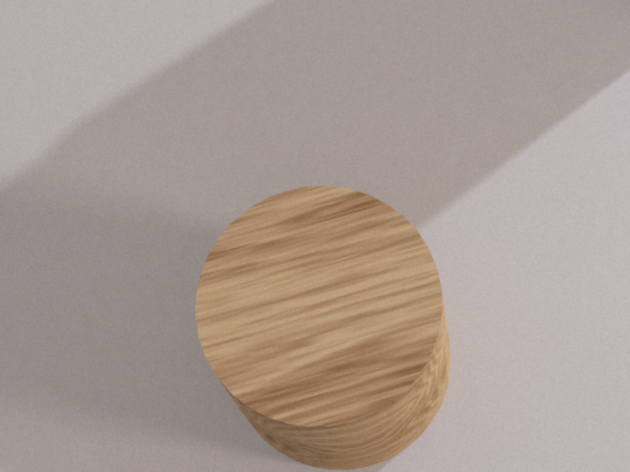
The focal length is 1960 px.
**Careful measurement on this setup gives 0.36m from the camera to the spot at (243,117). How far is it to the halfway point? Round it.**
0.18m

